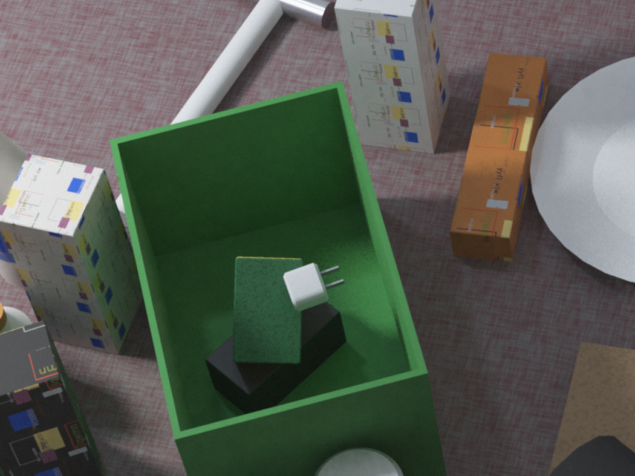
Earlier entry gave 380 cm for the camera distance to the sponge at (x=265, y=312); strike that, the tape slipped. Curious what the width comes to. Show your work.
Distance from the camera ≈ 200.9 cm
Edge pixels: (234, 309), (302, 311)
Apparent size = √((302 - 234)² + (311 - 309)²) = 68 px
Focal length ≈ 2440 px
True size = distance from the camera × apparent size / focal length = 200.9 × 68 / 2440 = 5.6 cm
